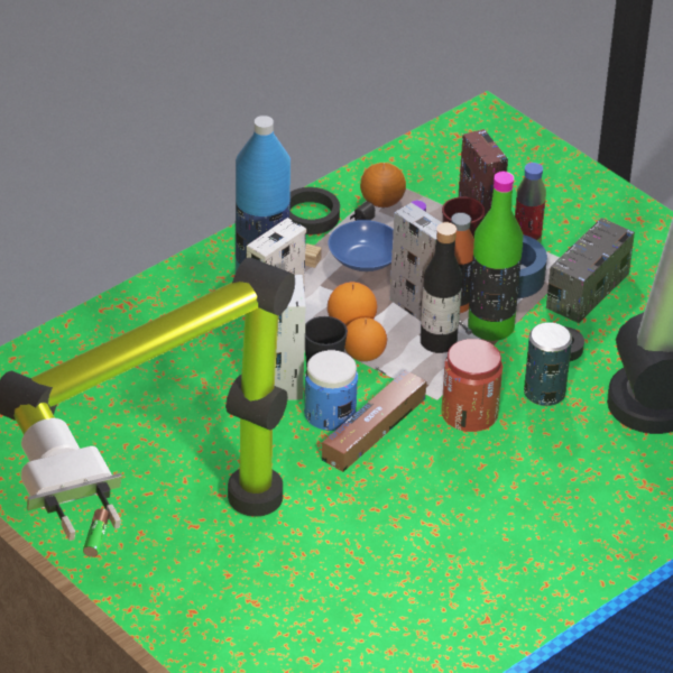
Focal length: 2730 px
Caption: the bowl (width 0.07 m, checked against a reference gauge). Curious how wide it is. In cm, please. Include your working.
Physical span = 7.0 cm, as given
No estimate is needed, so the answer is 7.0 cm.
